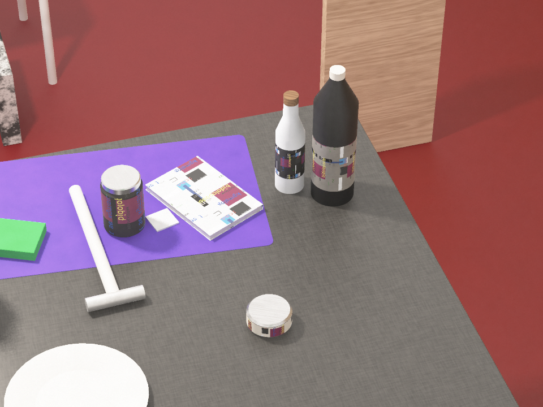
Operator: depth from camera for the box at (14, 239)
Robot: 2.87 metres
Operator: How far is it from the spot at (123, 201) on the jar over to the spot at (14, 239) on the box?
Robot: 0.23 metres
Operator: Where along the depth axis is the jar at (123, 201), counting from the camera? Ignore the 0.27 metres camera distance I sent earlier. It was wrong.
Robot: 2.84 metres
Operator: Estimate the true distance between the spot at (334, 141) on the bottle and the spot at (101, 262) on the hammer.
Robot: 0.51 metres
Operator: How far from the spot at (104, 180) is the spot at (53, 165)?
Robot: 0.27 metres
